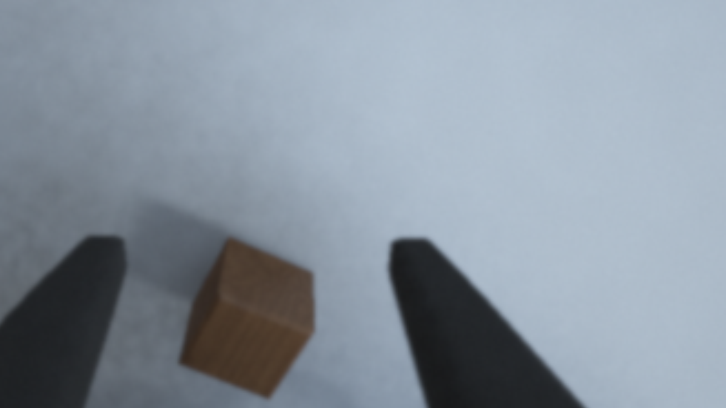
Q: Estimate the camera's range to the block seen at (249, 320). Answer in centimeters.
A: Roughly 15.5 cm from the viewpoint.
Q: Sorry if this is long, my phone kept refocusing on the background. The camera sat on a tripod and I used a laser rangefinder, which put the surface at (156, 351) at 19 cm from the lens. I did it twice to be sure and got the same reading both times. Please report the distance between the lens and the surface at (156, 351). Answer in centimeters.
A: It's 19 cm, as stated.
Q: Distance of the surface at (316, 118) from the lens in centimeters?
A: The camera is 15.6 cm from the surface at (316, 118).
